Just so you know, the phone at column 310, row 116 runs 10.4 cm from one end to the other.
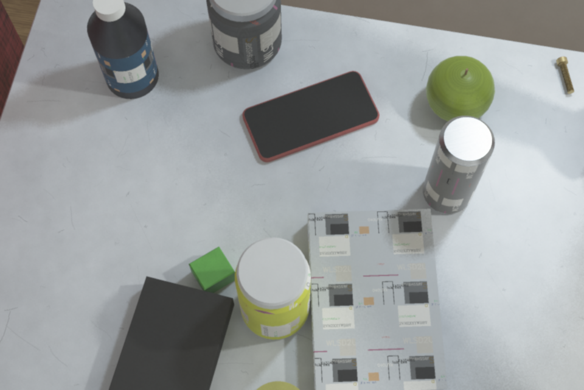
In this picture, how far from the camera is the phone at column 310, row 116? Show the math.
True size = 10.4 cm (given)
Edges: (251, 137), (369, 94)
Apparent size = √((369 - 251)² + (137 - 94)²) = 126 px
Focal length ≈ 940 px
Depth = focal length · true size / apparent size = 940 · 10.4 / 126 = 77.6 cm
